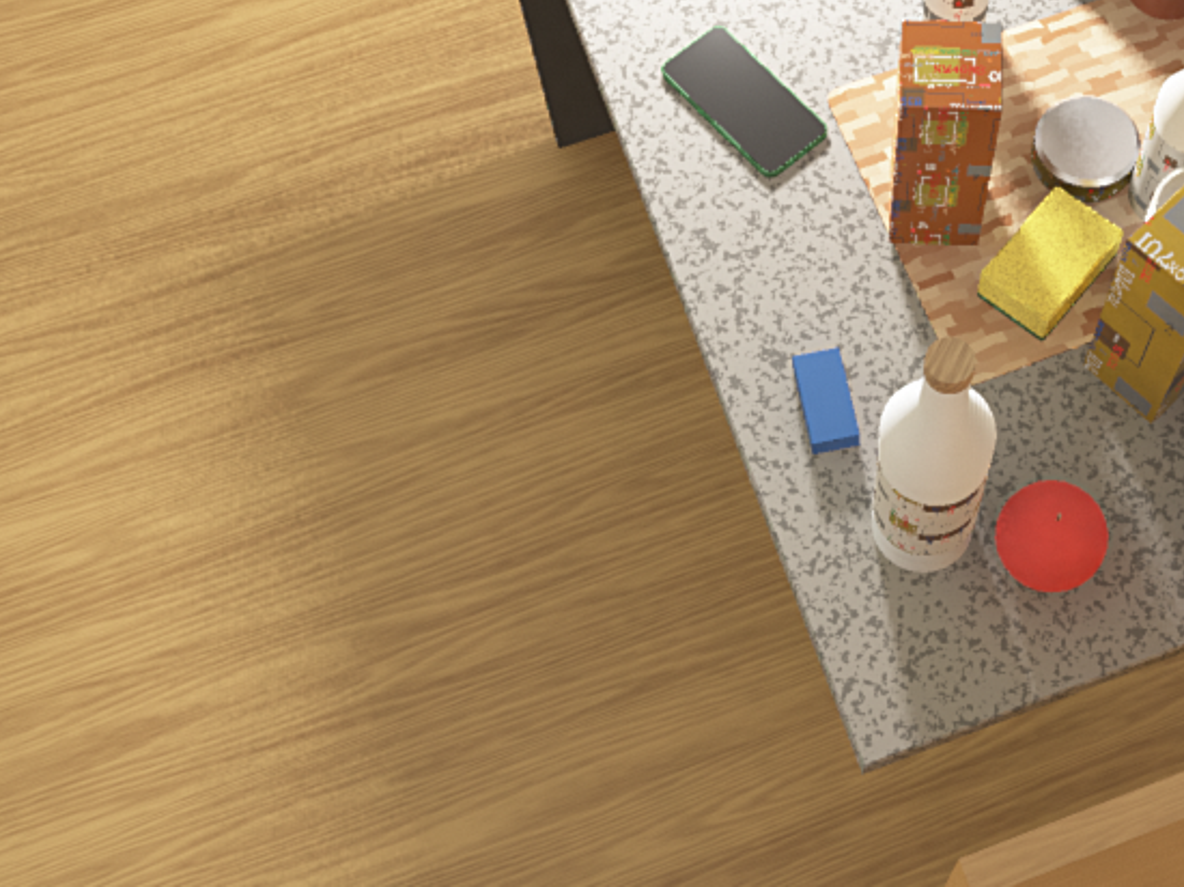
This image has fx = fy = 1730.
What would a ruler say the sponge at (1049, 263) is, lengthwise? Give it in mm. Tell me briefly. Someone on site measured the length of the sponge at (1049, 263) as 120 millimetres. No need to estimate: it's 120 millimetres.
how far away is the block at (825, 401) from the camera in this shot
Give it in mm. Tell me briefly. That's 1476 millimetres.
